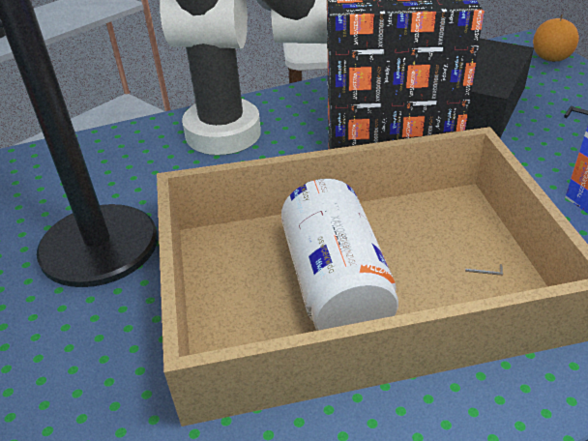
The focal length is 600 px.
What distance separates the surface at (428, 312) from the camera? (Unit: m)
Approximately 0.48 m
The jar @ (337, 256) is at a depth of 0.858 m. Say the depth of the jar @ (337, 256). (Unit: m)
0.858 m
